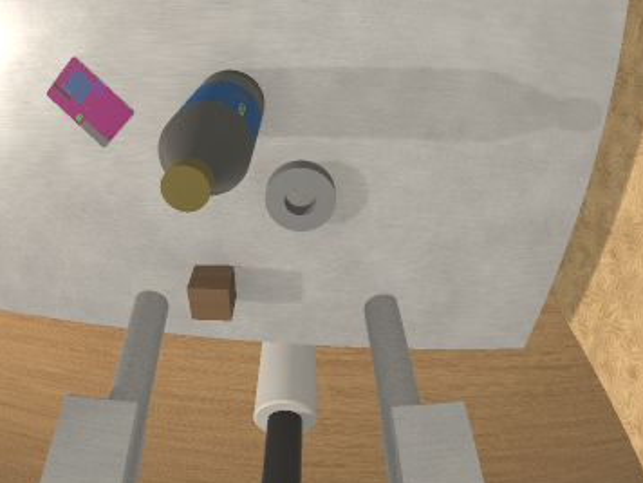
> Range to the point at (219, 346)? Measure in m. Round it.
1.83
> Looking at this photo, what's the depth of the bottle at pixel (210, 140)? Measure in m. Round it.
0.28
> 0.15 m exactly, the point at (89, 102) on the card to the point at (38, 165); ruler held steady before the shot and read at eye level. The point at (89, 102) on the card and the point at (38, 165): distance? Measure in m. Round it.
0.15
